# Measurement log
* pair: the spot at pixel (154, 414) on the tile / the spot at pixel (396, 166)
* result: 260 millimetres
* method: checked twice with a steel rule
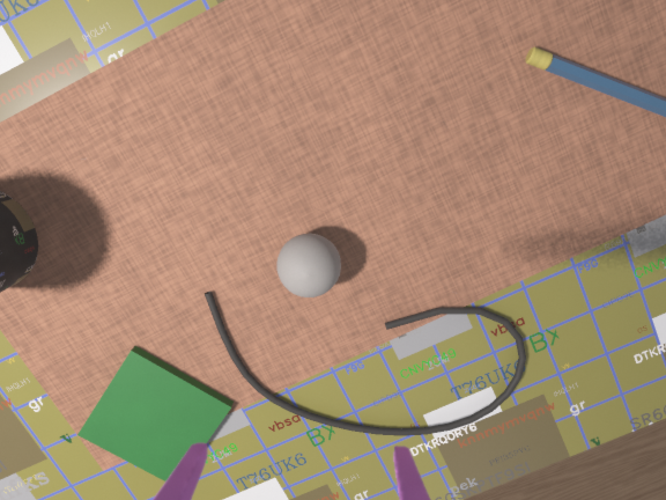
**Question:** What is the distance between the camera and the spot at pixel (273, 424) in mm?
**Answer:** about 401 millimetres

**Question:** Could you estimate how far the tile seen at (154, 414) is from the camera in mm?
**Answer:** about 388 millimetres

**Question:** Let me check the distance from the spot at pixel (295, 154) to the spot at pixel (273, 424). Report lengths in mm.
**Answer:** about 212 millimetres

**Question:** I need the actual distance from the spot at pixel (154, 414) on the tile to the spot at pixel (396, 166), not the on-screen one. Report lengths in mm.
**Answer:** 260 millimetres

